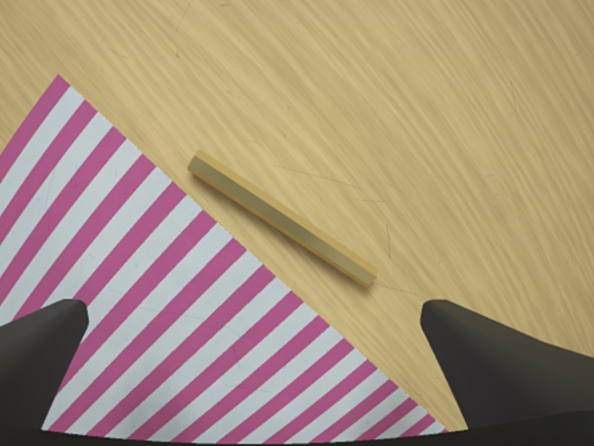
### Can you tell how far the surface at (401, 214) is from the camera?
6.2 inches

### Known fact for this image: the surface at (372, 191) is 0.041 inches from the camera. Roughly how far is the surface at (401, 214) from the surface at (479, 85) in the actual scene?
2.1 inches

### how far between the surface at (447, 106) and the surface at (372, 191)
1.6 inches

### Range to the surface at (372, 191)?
0.041 inches can't be right. It looks like about 6.1 inches.

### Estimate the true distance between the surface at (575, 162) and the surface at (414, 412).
4.8 inches

